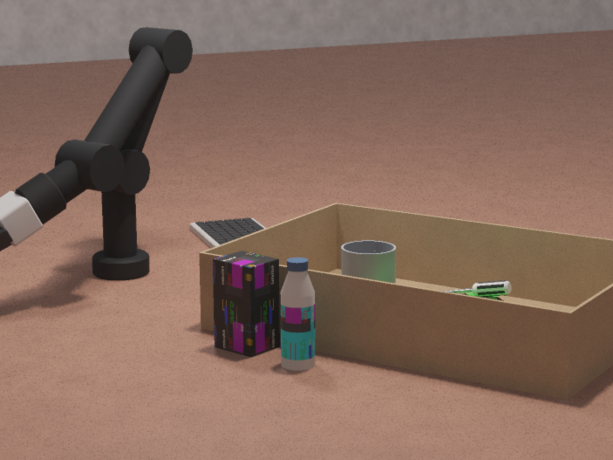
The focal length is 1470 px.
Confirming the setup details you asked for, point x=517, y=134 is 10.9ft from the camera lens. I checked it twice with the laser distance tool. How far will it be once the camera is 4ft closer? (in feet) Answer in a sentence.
That would be 6.9ft.
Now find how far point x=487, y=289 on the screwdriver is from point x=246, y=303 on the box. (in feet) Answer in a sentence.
It comes to 1.1ft.
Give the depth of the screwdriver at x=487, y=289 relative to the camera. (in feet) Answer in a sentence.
The camera is 6.4ft from the screwdriver at x=487, y=289.
